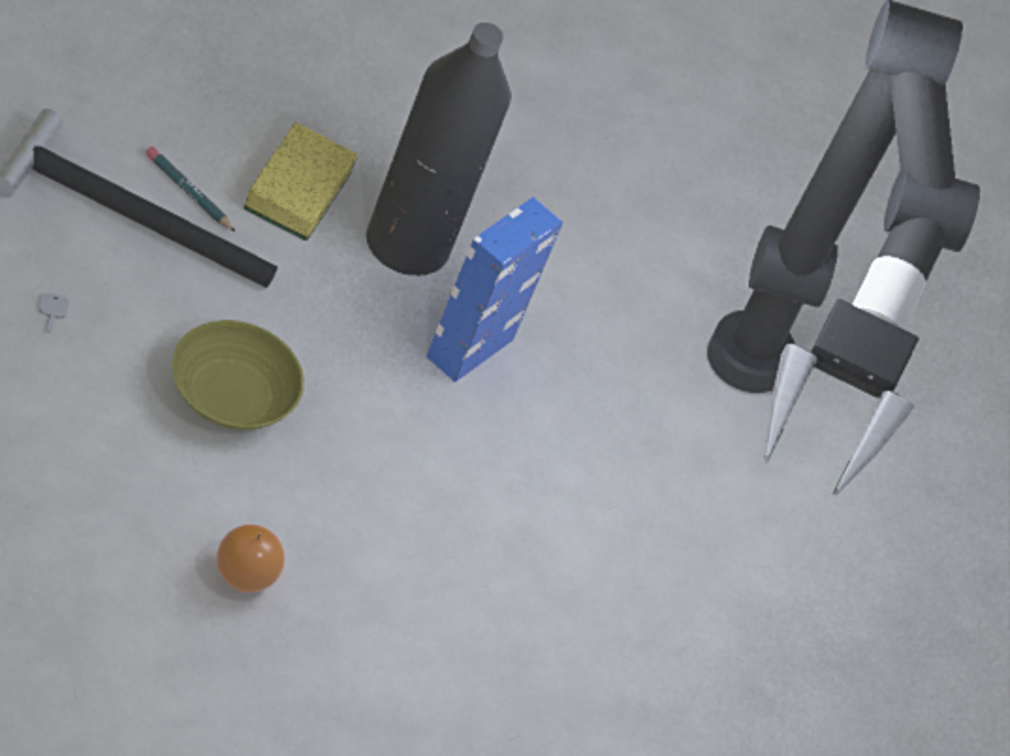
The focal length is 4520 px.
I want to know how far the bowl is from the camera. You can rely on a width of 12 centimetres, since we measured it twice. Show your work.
Real span ≈ 12.0 cm (given)
Opposite edges: (173, 375), (301, 375)
Apparent span = 301 - 173 = 128 px
Depth = focal length * real span / apparent span = 4520 * 12.0 / 128 = 423.8 cm
